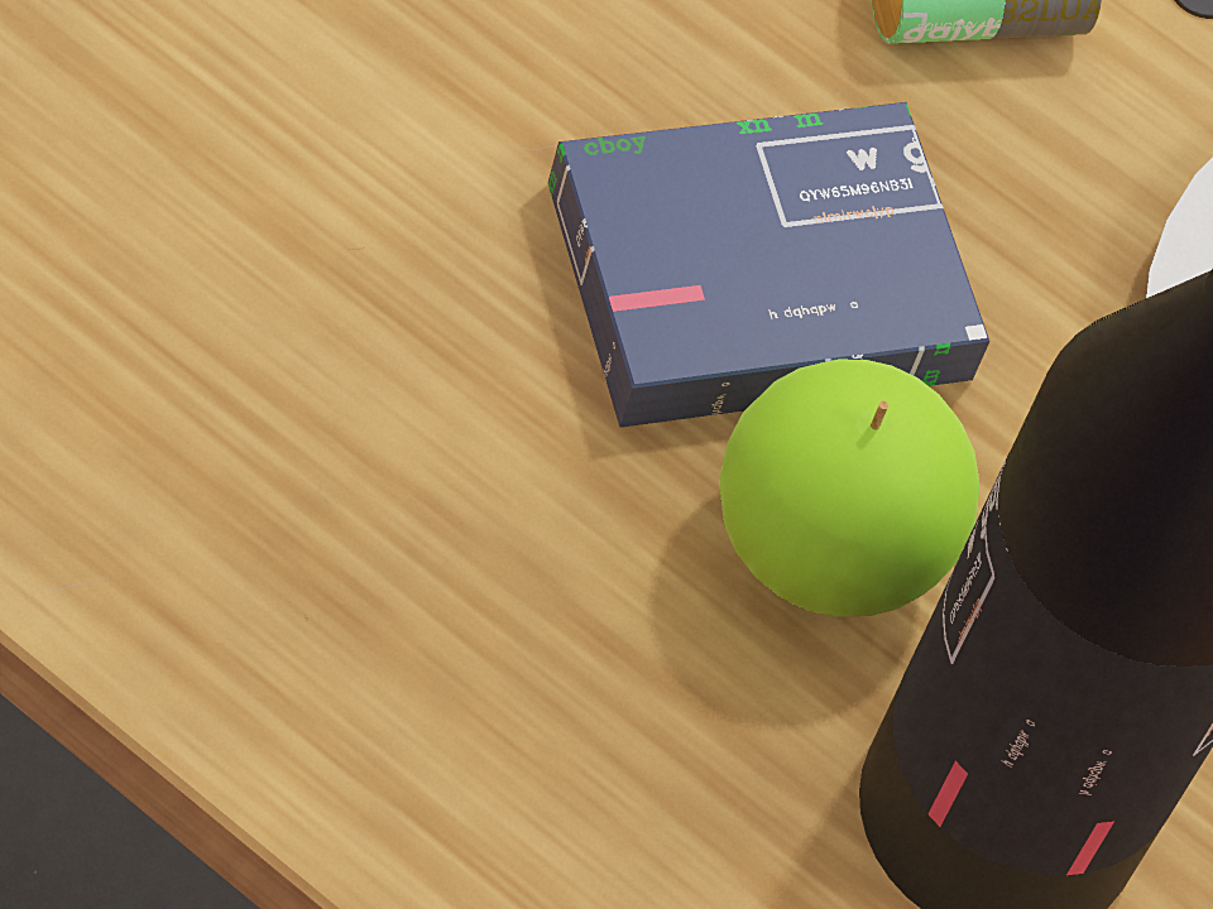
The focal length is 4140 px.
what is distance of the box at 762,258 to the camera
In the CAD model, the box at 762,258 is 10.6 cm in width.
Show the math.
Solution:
Real size ~ 10.6 cm (from the question)
Edge pixels: (578, 286), (952, 235)
Size in pixels = sqrt((952 - 578)**2 + (286 - 235)**2) = 377 px
Depth = focal length * real size / size in pixels = 4140 * 10.6 / 377 = 116.4 cm
